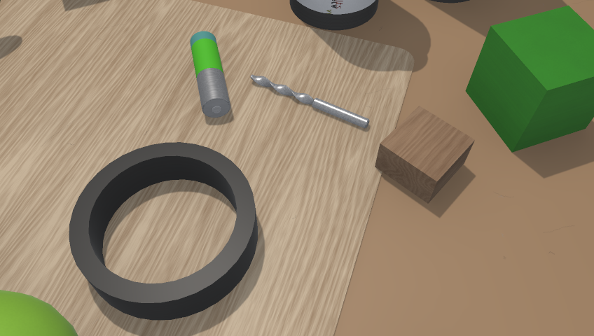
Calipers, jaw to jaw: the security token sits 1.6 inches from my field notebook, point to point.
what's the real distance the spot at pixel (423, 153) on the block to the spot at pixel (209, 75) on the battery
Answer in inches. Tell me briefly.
About 6 inches, straight-line.

